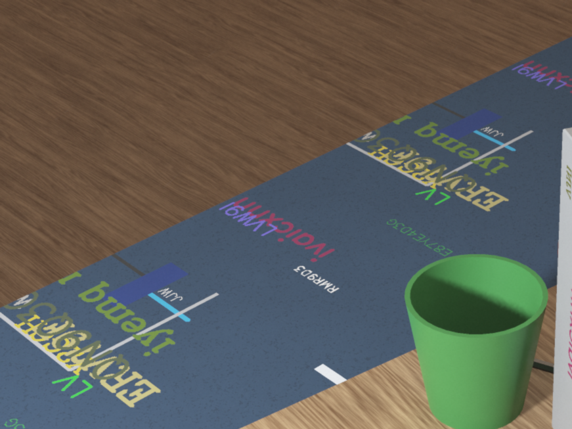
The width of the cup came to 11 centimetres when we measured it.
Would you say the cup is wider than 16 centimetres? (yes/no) No
